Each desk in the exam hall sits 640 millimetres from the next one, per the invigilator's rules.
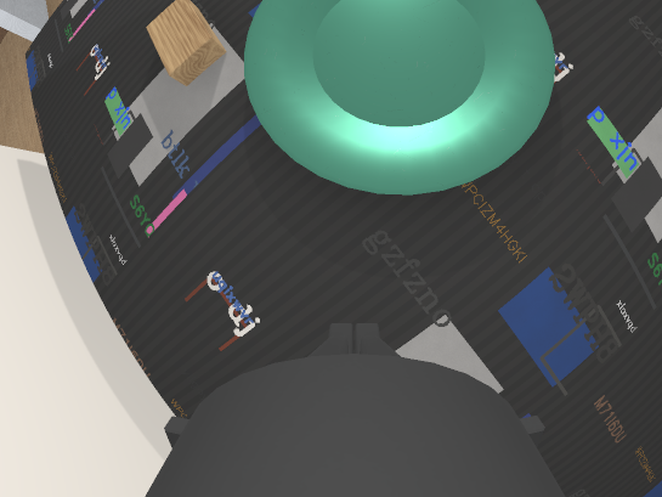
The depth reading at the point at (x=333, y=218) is 217 millimetres.
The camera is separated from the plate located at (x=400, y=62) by 197 millimetres.
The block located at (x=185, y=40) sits 207 millimetres from the camera.
